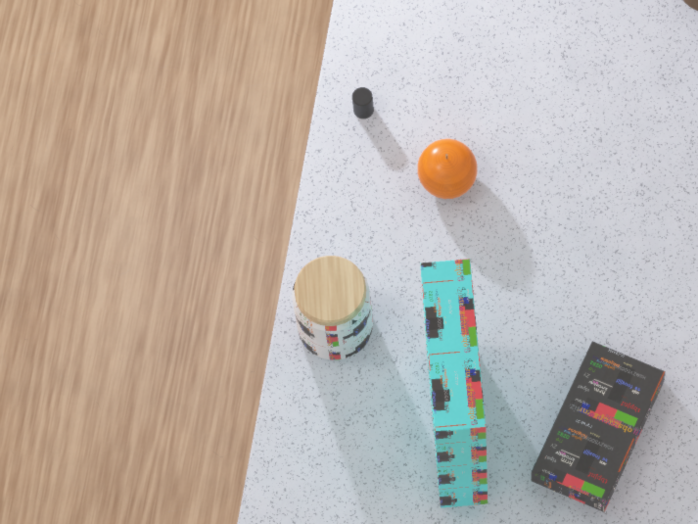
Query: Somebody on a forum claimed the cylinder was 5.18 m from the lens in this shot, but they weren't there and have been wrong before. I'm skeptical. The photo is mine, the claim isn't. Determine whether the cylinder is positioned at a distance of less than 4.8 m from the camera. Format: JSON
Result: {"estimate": true}
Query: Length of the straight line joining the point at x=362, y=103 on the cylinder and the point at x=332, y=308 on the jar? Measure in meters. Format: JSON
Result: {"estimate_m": 0.29}
